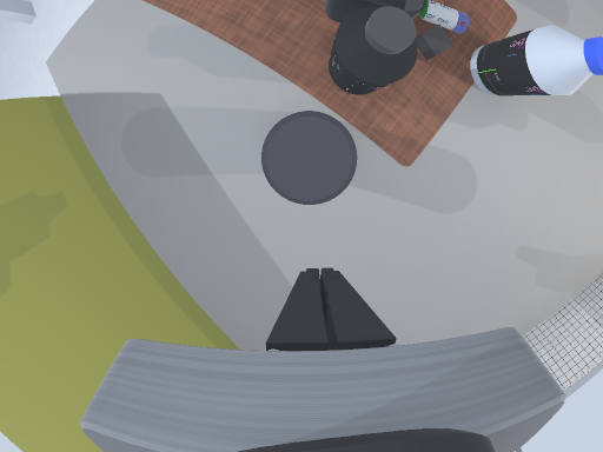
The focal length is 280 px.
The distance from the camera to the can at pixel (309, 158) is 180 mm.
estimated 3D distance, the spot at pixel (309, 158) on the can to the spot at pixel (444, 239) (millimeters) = 235
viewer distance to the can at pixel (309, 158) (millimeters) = 180
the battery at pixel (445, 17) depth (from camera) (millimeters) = 208
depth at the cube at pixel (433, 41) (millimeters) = 218
